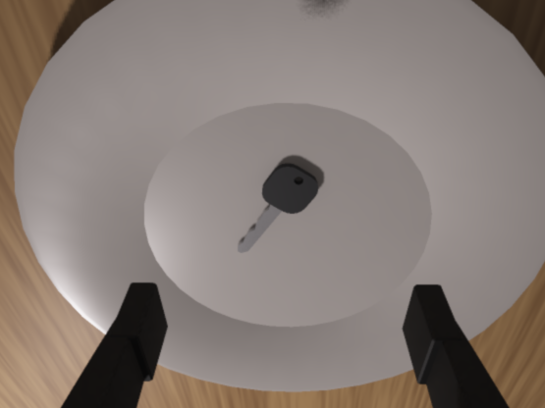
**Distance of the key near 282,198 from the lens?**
17.7 cm

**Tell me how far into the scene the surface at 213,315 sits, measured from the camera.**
22.8 cm

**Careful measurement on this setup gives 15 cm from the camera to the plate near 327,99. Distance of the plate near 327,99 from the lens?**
15 cm

